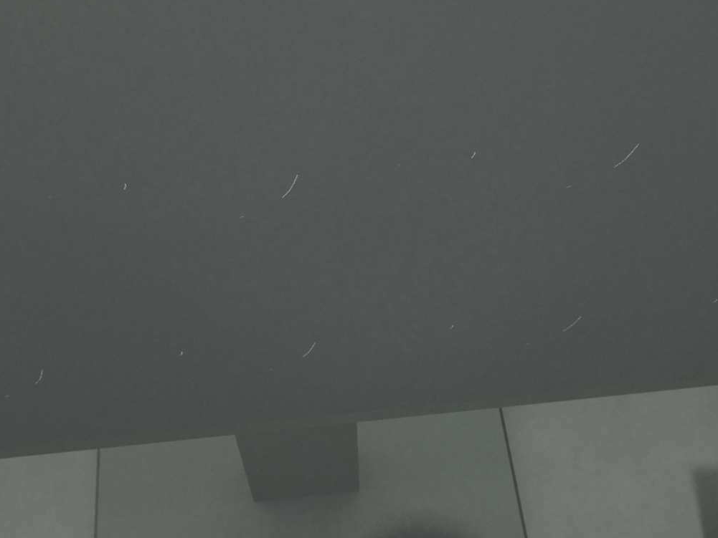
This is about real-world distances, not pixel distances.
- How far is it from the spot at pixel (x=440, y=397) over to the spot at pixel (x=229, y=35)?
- approx. 22 cm
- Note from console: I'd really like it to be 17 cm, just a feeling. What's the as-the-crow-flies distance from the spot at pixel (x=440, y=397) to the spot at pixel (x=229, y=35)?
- approx. 22 cm
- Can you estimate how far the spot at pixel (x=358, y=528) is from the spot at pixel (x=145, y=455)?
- approx. 12 cm
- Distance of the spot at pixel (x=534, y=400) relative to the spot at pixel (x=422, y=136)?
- approx. 19 cm
